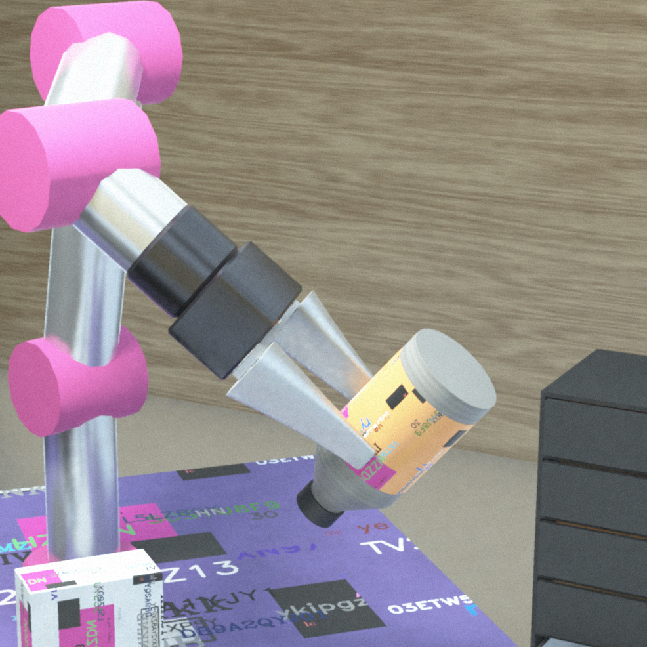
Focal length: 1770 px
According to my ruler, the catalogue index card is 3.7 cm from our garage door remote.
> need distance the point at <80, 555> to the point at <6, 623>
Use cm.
7.8
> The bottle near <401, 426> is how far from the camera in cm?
107.5
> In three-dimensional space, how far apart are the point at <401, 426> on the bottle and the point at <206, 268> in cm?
15.3
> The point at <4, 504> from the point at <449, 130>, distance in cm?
266.8
